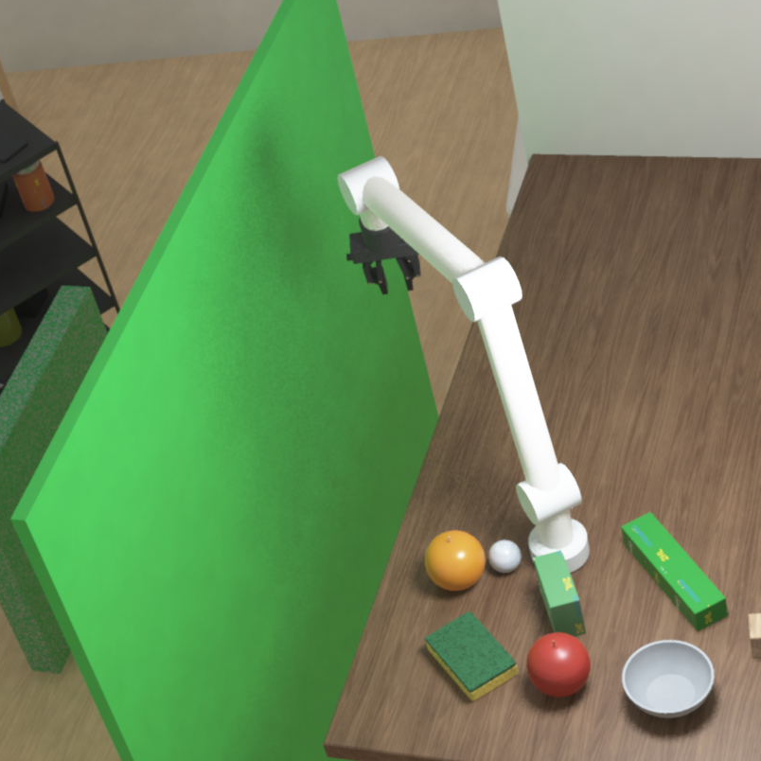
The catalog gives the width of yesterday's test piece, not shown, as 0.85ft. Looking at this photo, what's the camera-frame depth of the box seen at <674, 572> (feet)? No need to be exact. The box seen at <674, 572> sits 9ft from the camera.
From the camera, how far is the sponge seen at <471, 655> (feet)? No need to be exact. The camera is separated from the sponge seen at <471, 655> by 9ft.
